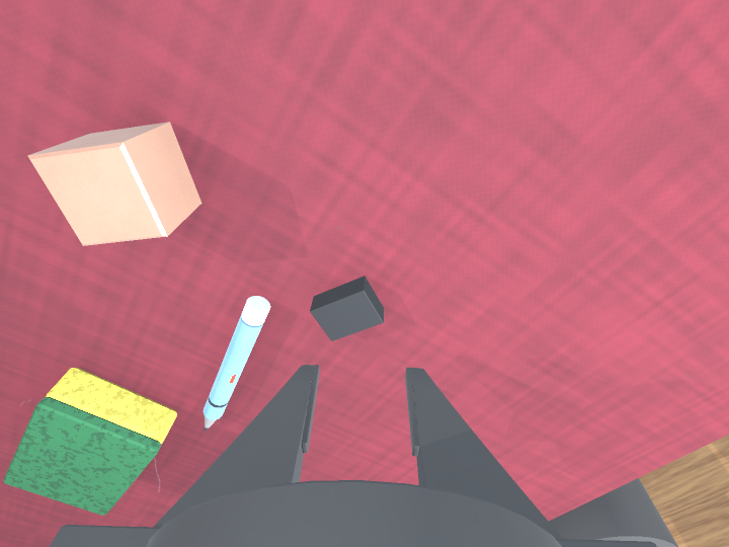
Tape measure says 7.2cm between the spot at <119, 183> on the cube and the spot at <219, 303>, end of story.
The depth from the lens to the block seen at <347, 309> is 15.3cm.
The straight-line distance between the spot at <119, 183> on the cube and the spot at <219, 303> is 7.2cm.
